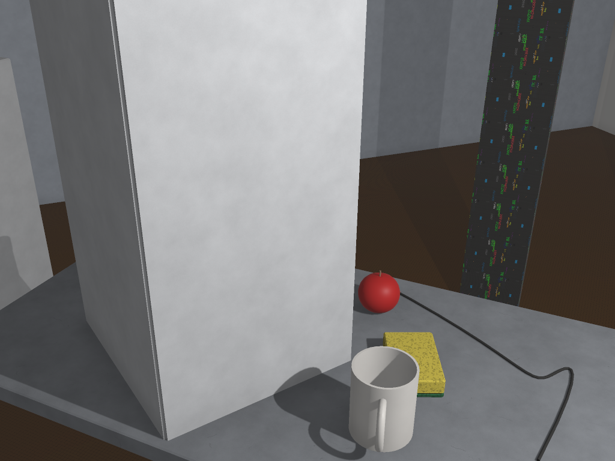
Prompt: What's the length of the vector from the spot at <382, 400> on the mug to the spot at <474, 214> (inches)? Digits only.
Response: 68.9

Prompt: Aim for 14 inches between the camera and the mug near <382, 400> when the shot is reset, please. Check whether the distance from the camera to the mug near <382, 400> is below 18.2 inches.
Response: No

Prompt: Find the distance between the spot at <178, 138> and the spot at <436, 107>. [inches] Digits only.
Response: 142.4

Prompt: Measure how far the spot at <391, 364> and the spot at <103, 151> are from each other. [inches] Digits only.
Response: 17.4

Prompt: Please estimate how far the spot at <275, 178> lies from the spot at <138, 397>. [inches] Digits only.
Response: 14.4

